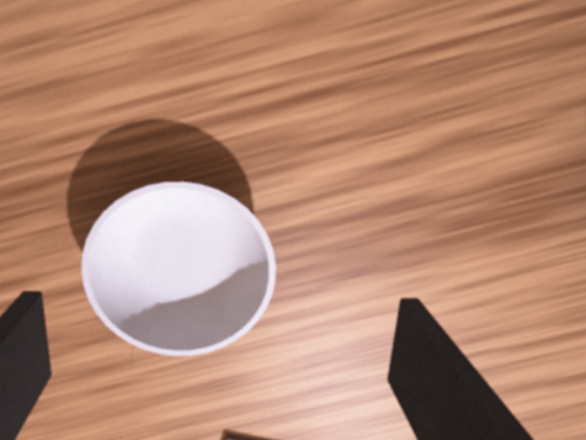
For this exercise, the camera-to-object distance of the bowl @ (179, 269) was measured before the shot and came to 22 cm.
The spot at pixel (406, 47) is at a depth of 20 cm.
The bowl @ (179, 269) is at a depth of 22 cm.
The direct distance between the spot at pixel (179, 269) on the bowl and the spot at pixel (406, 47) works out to 15 cm.
